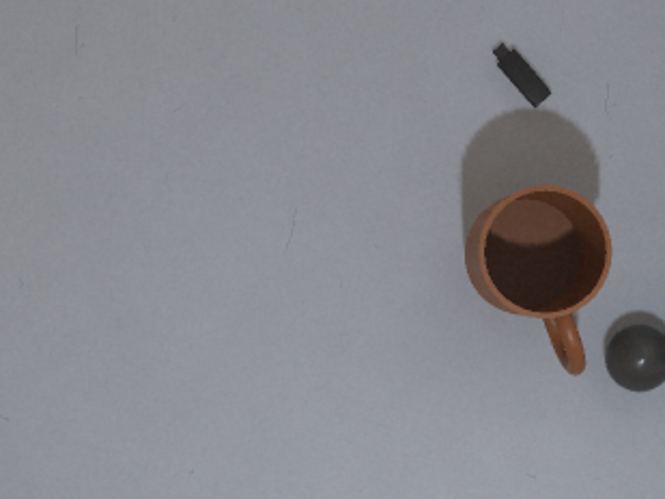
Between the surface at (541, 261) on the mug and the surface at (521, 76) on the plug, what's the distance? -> 10.8 cm
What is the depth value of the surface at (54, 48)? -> 117.7 cm
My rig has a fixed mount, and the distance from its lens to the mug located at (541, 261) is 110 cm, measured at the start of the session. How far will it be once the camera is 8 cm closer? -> 102 cm
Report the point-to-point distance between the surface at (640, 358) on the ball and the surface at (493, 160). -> 13.7 cm
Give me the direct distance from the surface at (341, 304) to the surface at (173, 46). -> 17 cm
